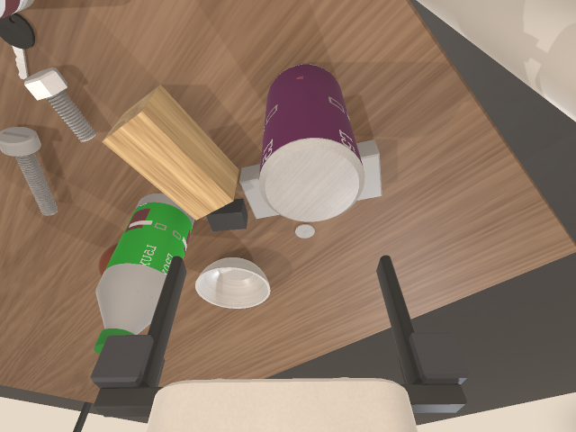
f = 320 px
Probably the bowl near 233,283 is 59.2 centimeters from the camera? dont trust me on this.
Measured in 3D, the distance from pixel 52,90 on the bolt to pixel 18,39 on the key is 4.2 centimeters.
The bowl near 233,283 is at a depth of 47.3 centimeters.
